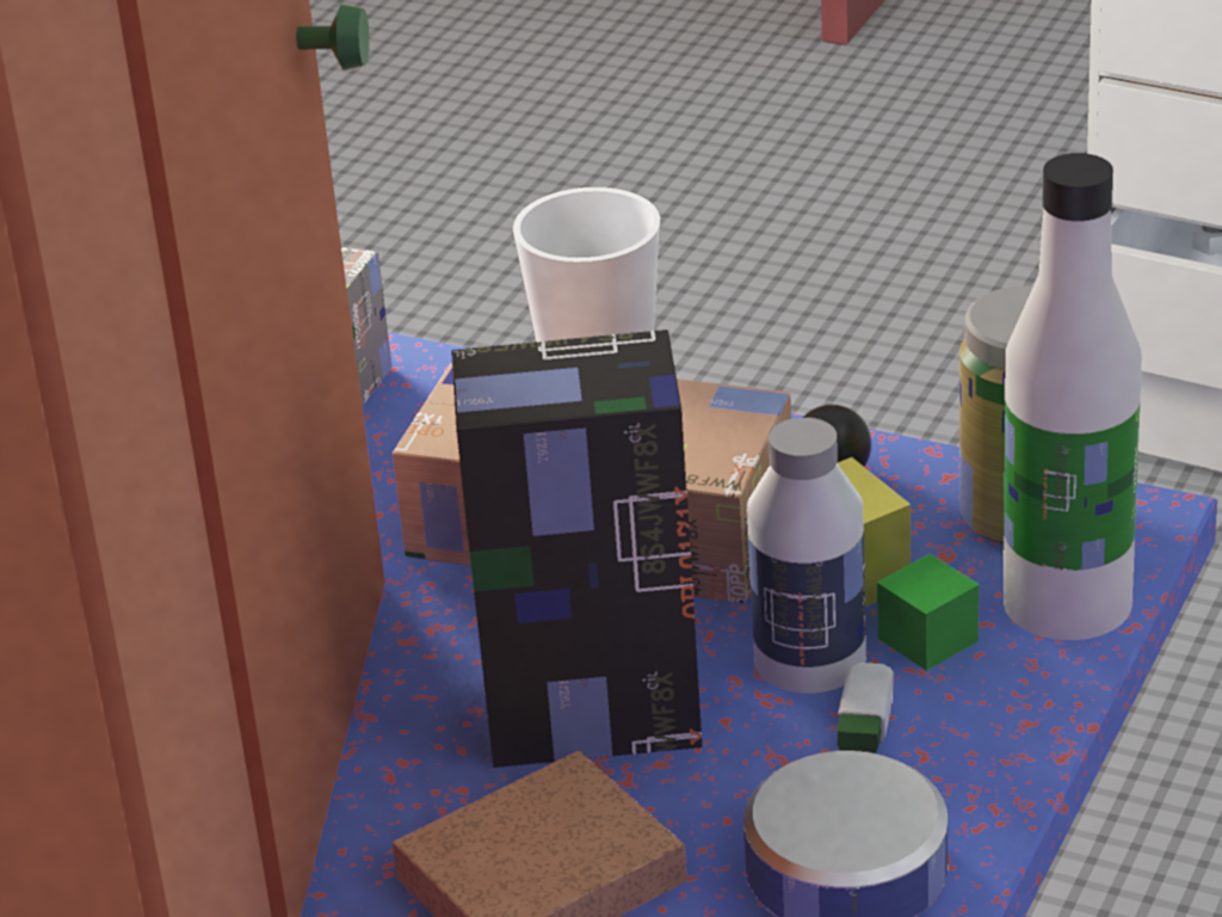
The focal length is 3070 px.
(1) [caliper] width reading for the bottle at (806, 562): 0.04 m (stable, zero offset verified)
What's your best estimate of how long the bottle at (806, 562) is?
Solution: approx. 0.1 m
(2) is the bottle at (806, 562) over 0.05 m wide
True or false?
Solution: false
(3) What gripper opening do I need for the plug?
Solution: approx. 0.02 m
